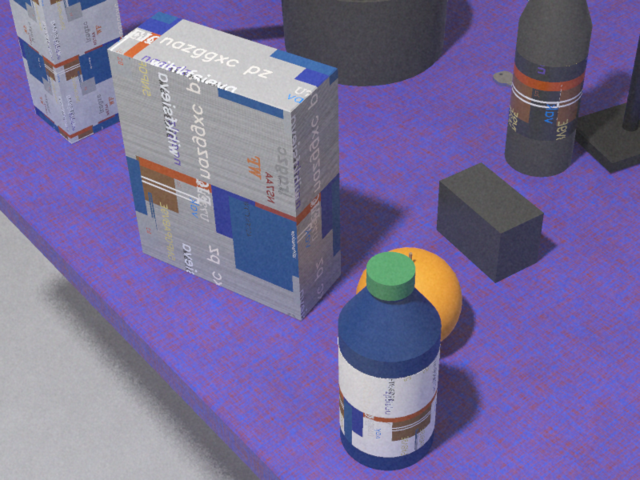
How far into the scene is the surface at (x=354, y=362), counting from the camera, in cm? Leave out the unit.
70.3
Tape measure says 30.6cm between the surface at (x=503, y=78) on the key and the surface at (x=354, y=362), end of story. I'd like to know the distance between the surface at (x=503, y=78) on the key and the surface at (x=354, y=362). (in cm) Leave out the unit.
30.6
